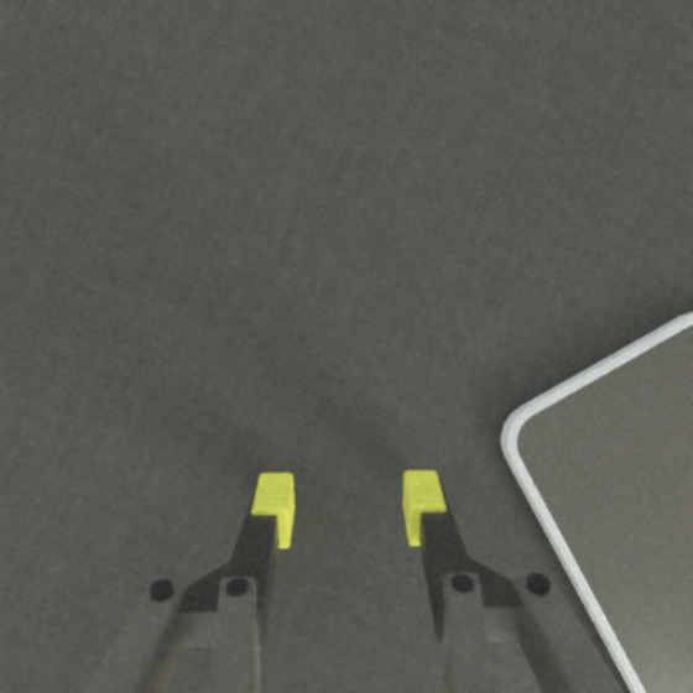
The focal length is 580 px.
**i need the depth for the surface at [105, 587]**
6.1 in

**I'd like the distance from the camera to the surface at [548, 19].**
6.7 in

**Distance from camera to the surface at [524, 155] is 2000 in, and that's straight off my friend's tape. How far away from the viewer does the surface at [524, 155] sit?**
Roughly 6.6 in. The 2000 in figure must have the wrong number or unit.

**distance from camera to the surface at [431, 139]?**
6.5 in

